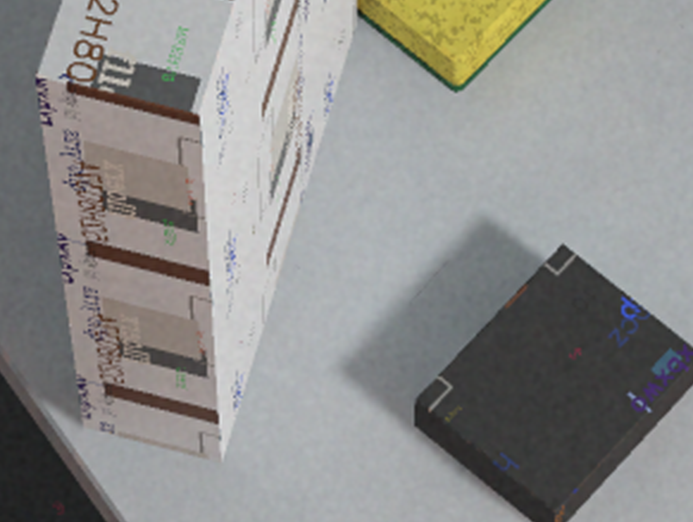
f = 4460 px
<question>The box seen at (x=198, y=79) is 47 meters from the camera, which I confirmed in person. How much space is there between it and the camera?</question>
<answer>About 1.5 meters, going by the photo. Is 47 meters a typo?</answer>
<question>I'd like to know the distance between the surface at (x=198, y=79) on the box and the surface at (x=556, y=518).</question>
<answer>0.33 meters</answer>
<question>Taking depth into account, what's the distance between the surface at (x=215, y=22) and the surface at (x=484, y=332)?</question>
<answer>0.31 meters</answer>
